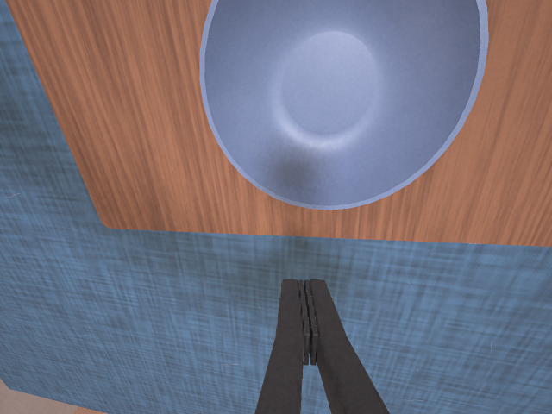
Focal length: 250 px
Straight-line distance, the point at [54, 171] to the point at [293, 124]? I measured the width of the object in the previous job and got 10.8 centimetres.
23.5 centimetres
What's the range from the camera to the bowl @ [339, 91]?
16.2 centimetres
